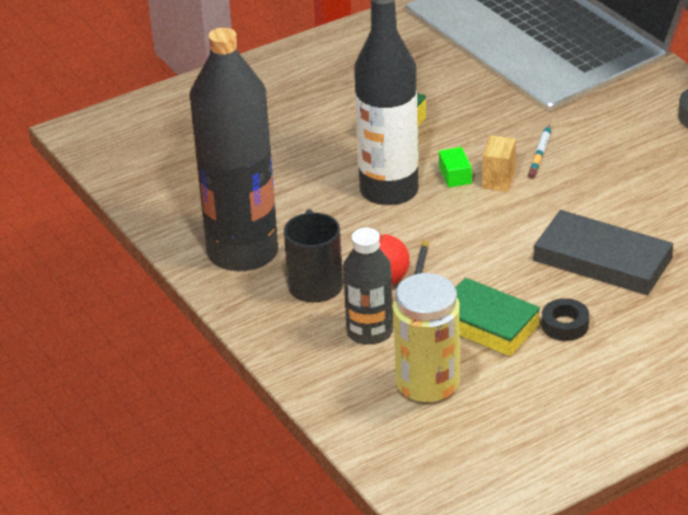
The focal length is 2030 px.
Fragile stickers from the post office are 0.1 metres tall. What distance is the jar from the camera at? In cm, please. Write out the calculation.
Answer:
Physical size ≈ 14.8 cm
Edge pixels: (426, 274), (426, 401)
Apparent size = 401 − 274 = 127 px
Distance from the camera = focal length × physical size / apparent size = 2030 × 14.8 / 127 = 236.6 cm
